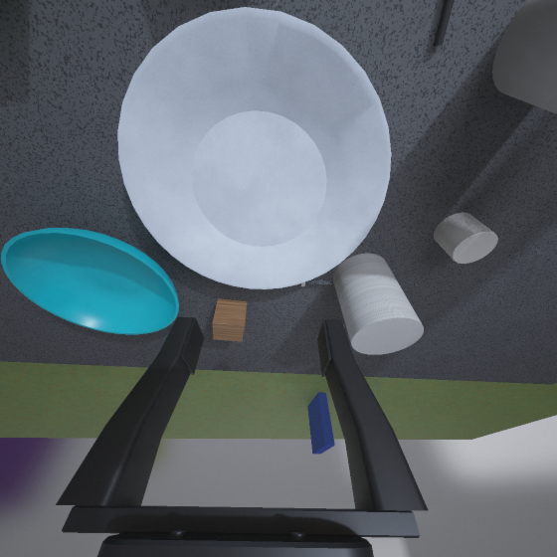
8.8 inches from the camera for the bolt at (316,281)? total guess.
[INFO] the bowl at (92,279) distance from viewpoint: 10.1 inches
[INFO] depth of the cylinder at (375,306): 7.7 inches
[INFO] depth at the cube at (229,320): 10.6 inches
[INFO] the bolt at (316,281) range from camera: 10.4 inches
